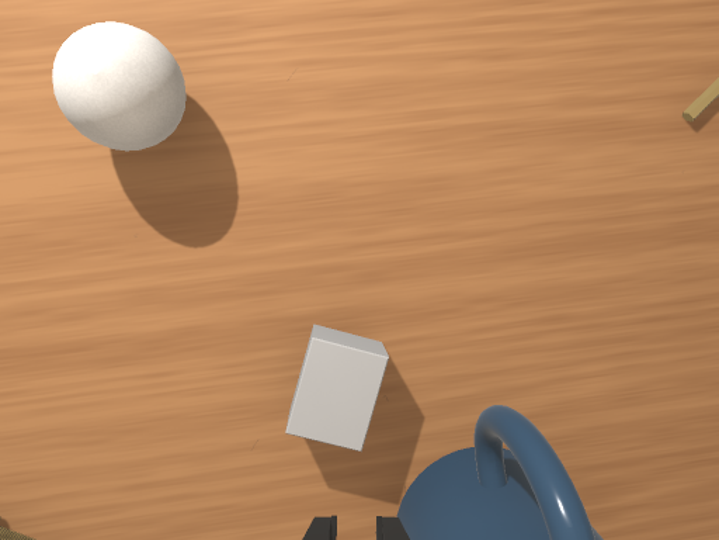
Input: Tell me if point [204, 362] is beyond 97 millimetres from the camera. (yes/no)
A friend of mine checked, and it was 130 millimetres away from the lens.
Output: Yes
